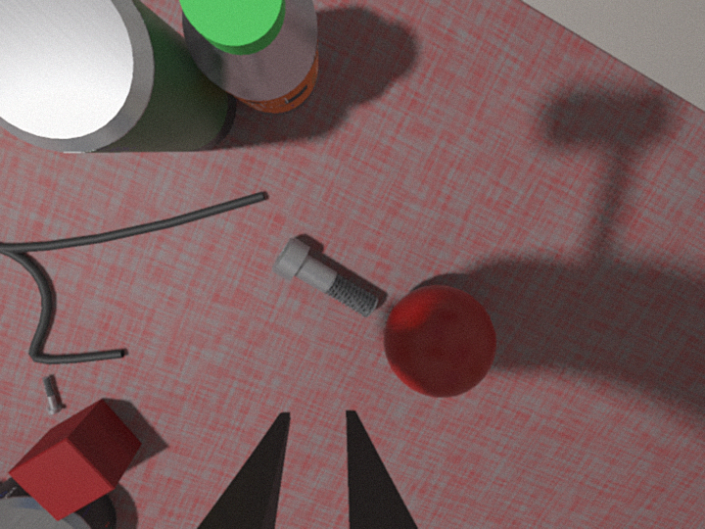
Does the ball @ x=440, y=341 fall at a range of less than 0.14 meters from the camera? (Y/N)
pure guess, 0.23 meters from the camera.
N
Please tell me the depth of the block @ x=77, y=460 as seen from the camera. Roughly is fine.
Depth: 0.25 meters.
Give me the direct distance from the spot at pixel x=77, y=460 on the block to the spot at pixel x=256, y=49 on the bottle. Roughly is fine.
Roughly 0.25 meters in a straight line.
